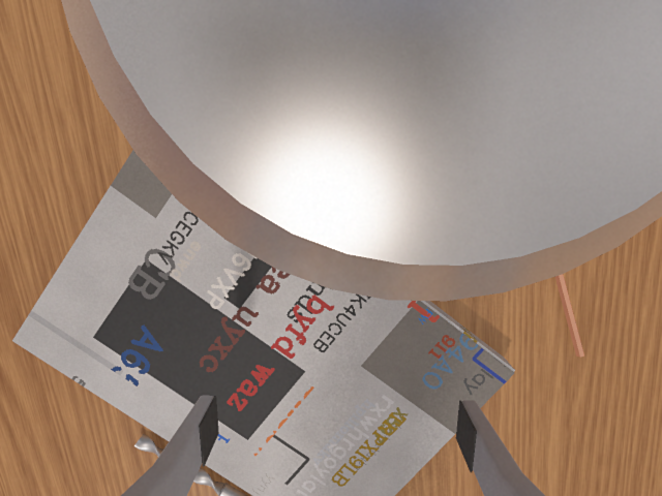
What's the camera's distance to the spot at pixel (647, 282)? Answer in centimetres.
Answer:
16.3 centimetres
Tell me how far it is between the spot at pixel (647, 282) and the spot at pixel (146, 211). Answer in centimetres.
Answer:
21.4 centimetres
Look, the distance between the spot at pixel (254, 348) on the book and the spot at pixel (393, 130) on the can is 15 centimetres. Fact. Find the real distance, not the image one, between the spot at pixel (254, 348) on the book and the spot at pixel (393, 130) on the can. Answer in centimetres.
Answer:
15 centimetres
